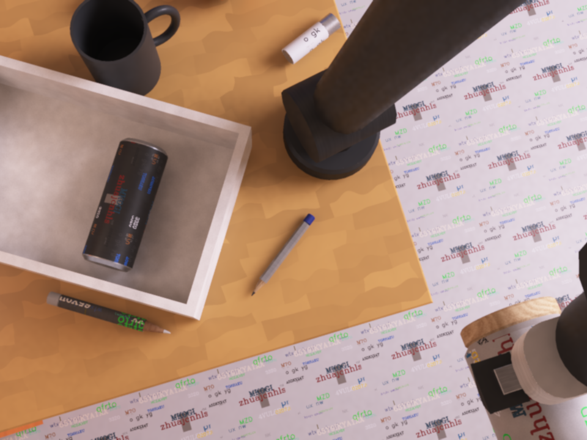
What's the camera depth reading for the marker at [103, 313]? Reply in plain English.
About 791 mm from the camera.

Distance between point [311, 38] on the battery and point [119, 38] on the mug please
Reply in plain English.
Roughly 217 mm in a straight line.

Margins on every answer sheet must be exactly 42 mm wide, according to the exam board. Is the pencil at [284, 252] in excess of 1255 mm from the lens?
no

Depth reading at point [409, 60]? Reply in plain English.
Roughly 451 mm.

